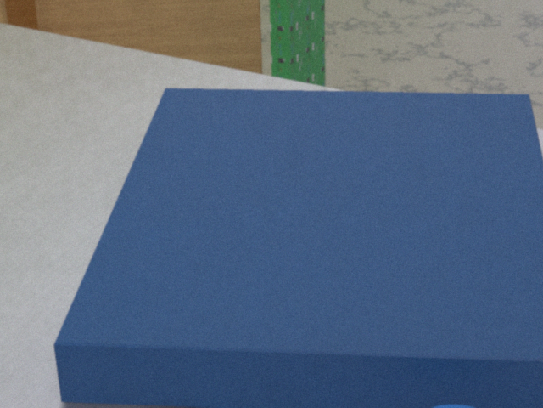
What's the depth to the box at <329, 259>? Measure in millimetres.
518 mm
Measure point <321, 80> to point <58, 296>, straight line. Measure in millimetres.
1511 mm
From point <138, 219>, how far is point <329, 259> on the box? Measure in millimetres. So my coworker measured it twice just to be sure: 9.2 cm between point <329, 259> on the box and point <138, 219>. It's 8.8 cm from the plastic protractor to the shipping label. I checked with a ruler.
92 mm
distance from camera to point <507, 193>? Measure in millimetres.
563 mm
